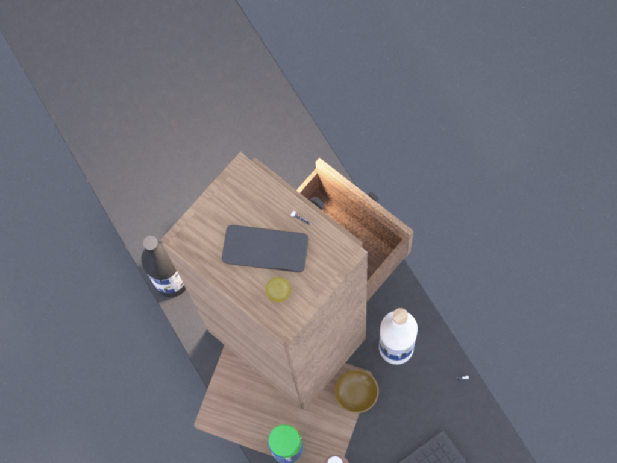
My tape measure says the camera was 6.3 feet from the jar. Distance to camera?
6.3 feet.
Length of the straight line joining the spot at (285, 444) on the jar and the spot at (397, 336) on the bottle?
Roughly 0.8 feet.
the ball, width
Roughly 0.1 feet.
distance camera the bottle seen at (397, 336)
Roughly 6.2 feet.
